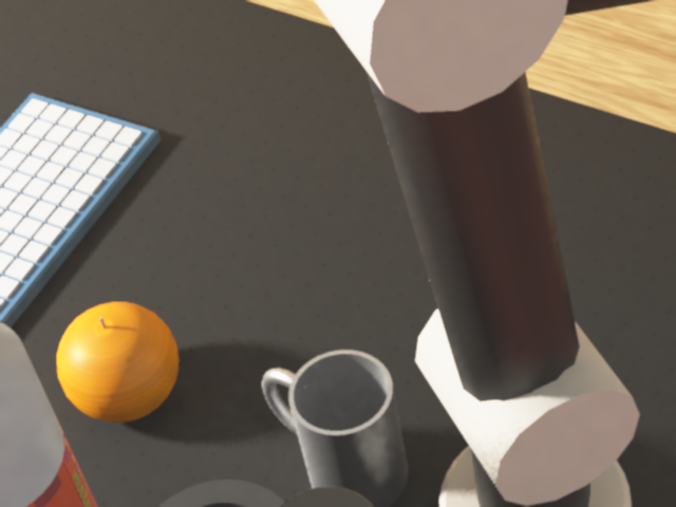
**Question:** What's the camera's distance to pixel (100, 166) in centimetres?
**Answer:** 128.2cm.

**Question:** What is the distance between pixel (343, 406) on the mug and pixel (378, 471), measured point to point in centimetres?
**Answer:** 6.2cm.

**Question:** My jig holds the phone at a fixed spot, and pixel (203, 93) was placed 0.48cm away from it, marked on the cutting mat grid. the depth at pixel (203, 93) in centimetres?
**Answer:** Roughly 134.8cm. The 0.48cm figure must have the wrong number or unit.

